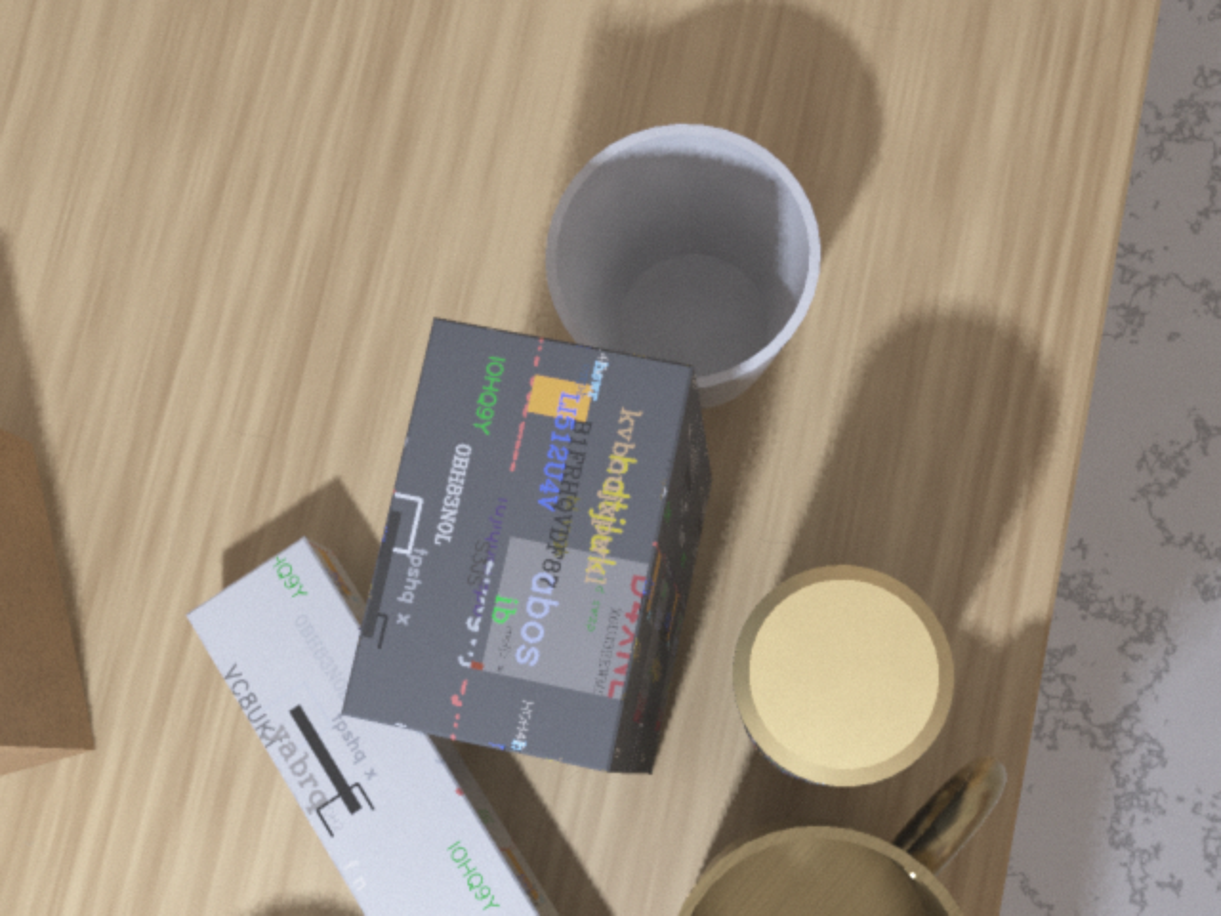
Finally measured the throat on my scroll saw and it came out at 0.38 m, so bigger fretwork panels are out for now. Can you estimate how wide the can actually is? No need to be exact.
0.05 m

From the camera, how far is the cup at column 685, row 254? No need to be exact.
0.57 m

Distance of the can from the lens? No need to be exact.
0.42 m

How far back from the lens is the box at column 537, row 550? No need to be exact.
0.4 m

